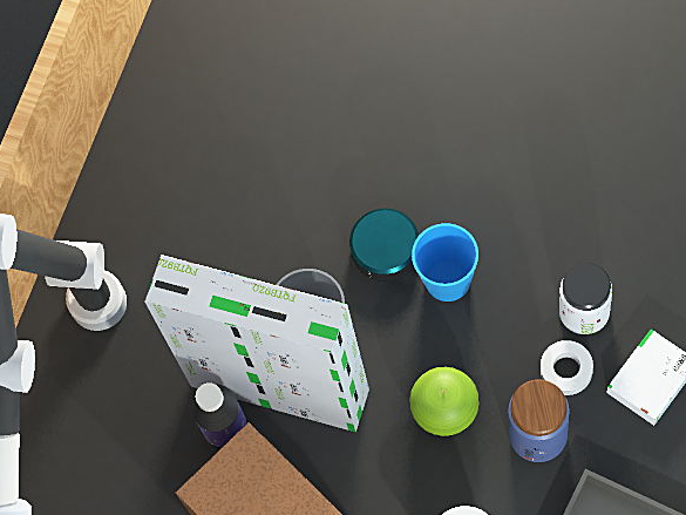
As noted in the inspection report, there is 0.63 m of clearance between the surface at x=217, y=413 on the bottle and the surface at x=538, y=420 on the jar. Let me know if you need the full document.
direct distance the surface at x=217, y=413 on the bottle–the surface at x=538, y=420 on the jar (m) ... 0.63
